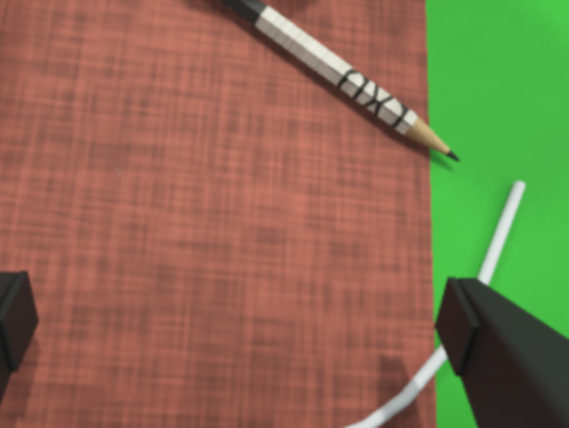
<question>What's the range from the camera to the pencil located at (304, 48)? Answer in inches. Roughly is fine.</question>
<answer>8 inches</answer>
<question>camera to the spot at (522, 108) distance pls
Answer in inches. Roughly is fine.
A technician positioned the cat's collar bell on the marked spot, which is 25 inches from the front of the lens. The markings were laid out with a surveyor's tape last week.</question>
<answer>9 inches</answer>
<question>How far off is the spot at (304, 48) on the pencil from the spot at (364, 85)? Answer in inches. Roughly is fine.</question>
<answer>1 inch</answer>
